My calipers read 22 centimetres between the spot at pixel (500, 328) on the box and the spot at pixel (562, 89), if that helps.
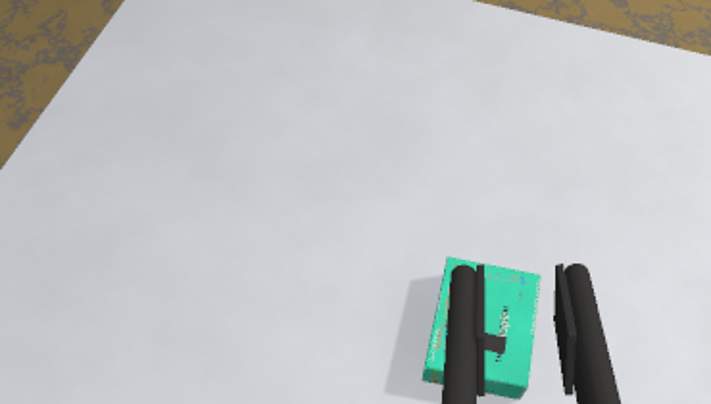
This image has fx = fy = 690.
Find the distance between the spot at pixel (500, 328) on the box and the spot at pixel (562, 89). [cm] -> 22 cm
